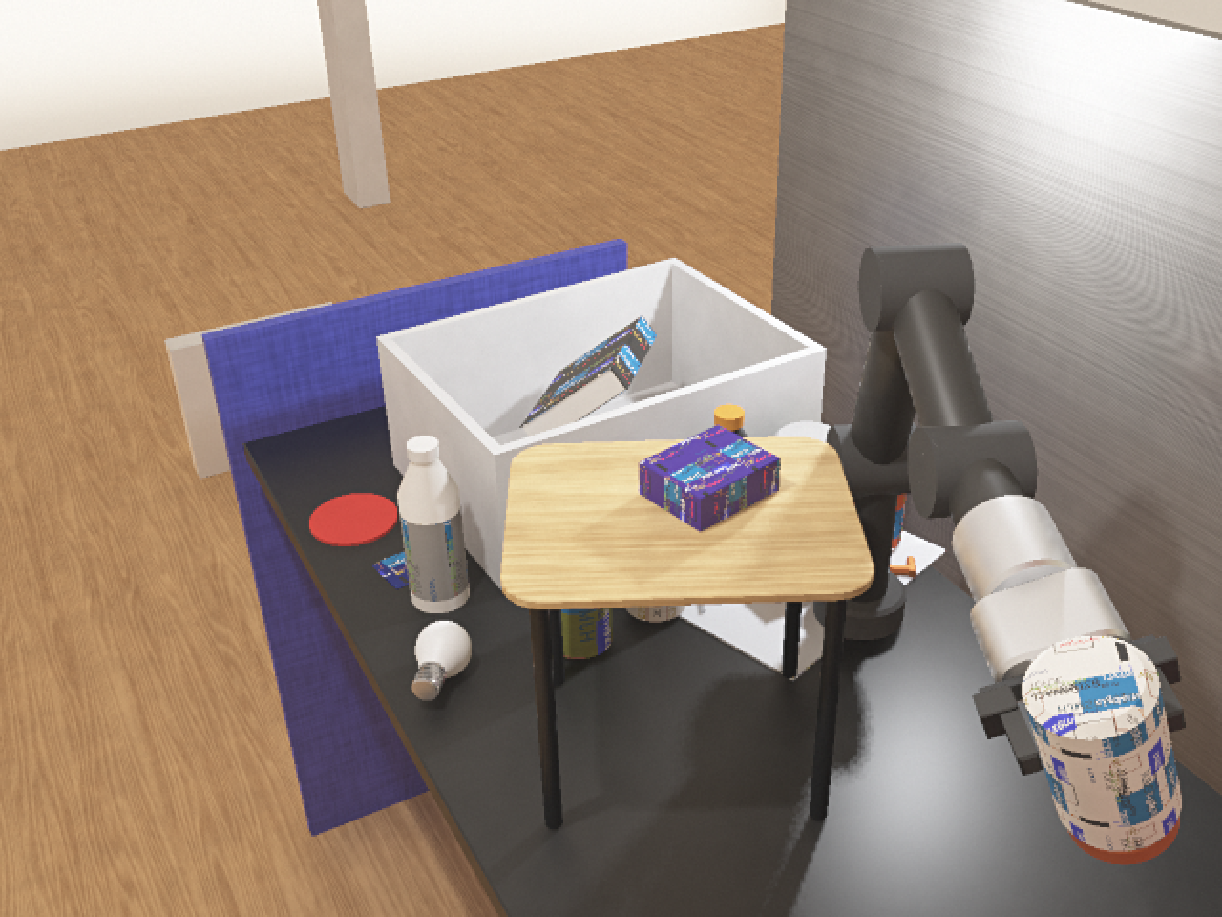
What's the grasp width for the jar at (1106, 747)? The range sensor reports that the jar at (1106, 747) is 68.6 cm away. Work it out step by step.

Distance ≈ 68.6 cm (as stated)
Edges: (1042, 762), (1170, 737)
Apparent size = √((1170 - 1042)² + (762 - 737)²) = 130 px
Focal length ≈ 1270 px
Physical size = distance · apparent size / focal length = 68.6 · 130 / 1270 = 7.0 cm
